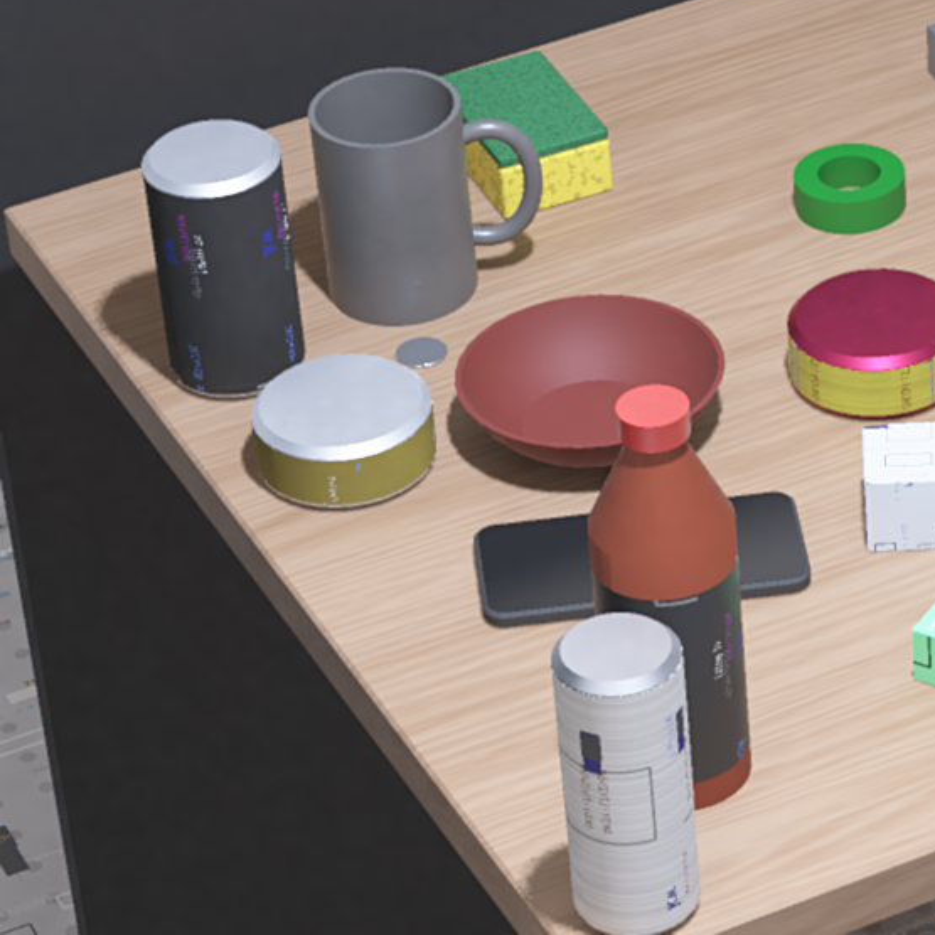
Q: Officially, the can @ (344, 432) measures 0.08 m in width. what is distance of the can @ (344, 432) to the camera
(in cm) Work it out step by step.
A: Actual span = 8.0 cm (your figure)
Endpoints: (255, 442), (433, 420)
Apparent span = √((433 − 255)² + (442 − 420)²) = 179 px
Focal length ≈ 4950 px
Depth = focal length × actual span ÷ apparent span = 4950 × 8.0 ÷ 179 = 221.2 cm
